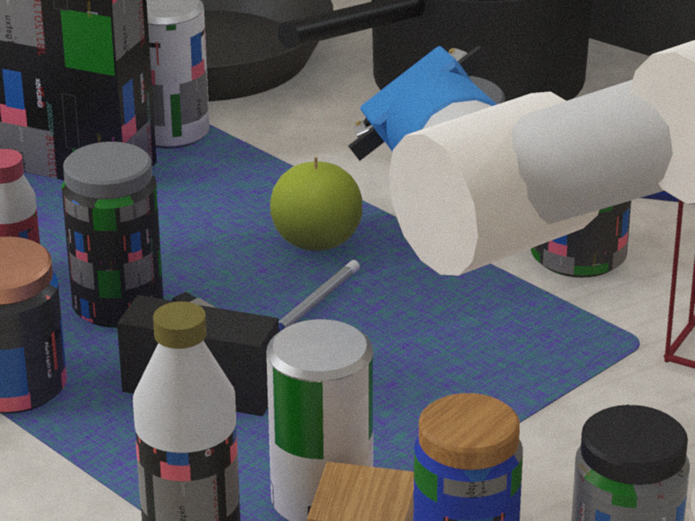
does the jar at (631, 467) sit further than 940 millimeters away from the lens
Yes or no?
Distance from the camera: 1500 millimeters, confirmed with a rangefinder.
yes
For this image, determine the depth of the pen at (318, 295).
2055 millimeters
